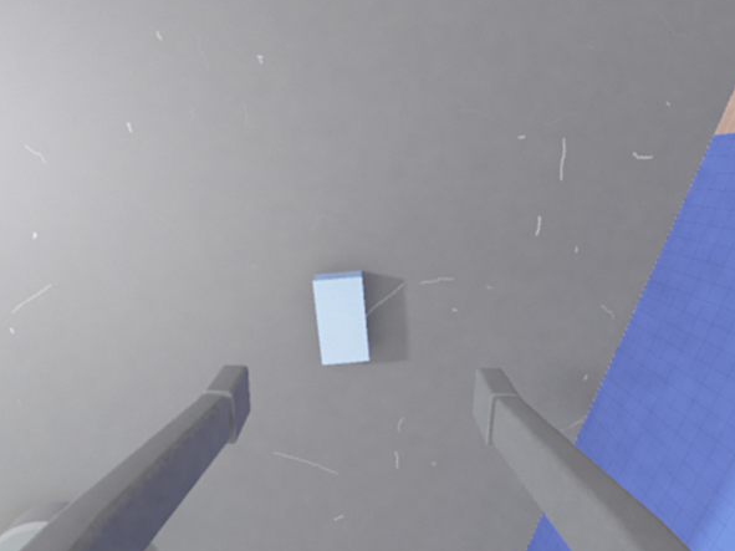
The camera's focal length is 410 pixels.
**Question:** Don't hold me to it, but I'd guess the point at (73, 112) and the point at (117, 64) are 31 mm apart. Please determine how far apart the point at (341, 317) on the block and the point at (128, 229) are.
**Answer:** 138 mm

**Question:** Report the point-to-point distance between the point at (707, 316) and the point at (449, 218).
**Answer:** 544 mm

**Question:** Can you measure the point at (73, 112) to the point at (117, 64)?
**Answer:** 37 mm

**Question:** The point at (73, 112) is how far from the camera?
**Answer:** 232 mm

